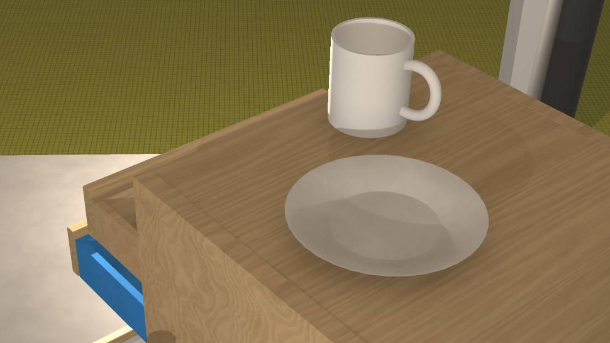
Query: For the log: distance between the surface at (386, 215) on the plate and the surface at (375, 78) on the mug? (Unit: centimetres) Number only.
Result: 13.6
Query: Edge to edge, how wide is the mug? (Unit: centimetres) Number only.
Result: 9.9
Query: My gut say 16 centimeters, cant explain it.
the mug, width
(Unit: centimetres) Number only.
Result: 9.9
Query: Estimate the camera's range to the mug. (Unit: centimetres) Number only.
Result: 90.8
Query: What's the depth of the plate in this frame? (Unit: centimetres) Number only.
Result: 84.2
